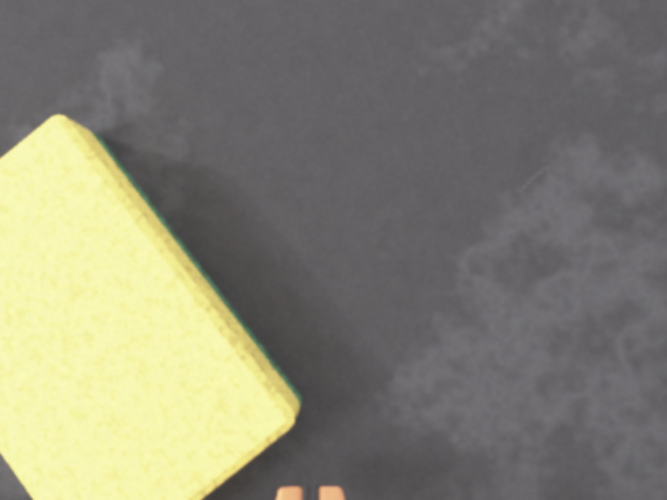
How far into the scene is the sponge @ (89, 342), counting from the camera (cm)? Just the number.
15.4
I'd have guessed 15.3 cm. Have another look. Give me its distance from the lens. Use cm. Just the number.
15.4
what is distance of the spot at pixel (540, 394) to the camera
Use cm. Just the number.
17.4
